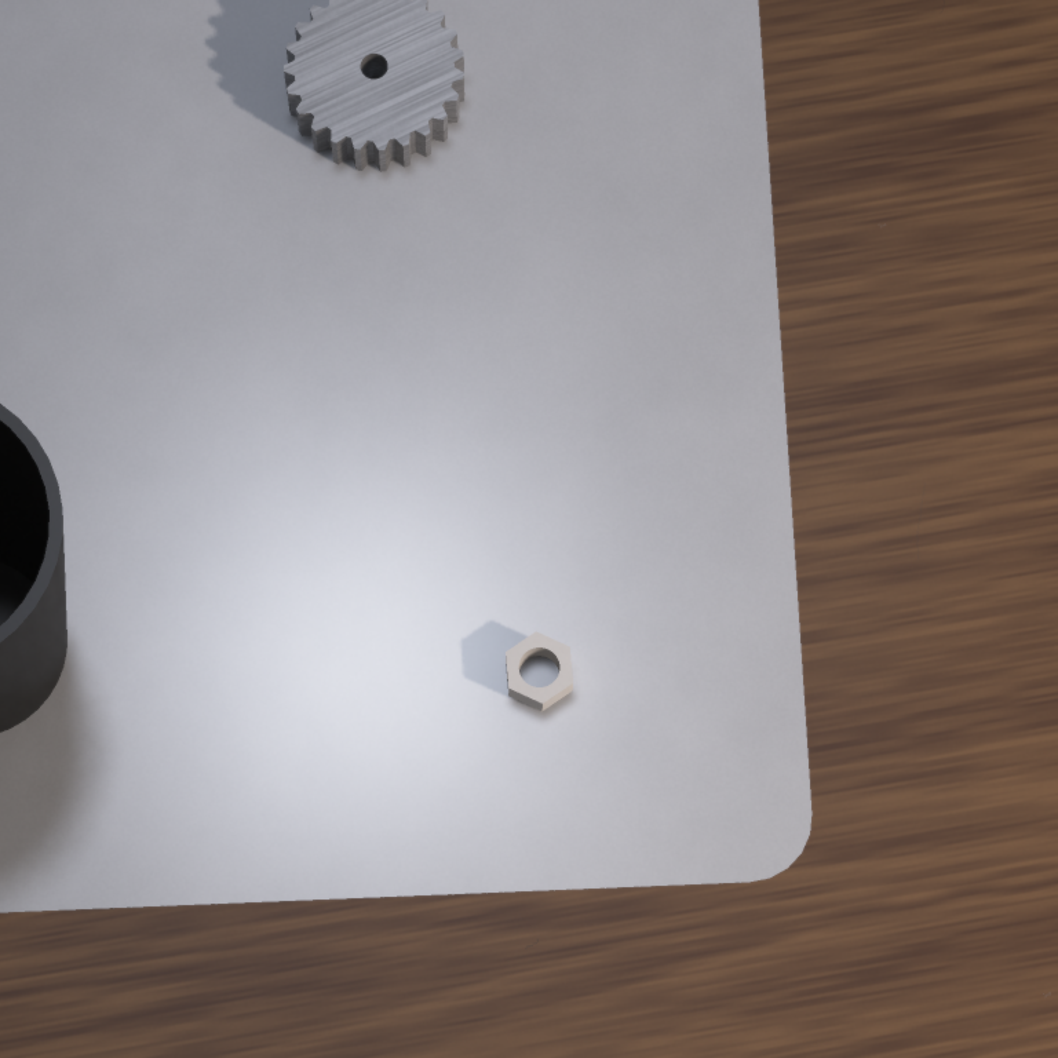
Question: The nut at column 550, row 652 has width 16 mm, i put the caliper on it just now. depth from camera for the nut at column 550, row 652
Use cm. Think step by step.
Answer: True size = 1.6 cm (your figure)
Edges: (508, 673), (571, 668)
Apparent size = √((571 − 508)² + (673 − 668)²) = 63 px
Focal length ≈ 3750 px
Depth = focal length × true size ÷ apparent size = 3750 × 1.6 ÷ 63 = 95.2 cm
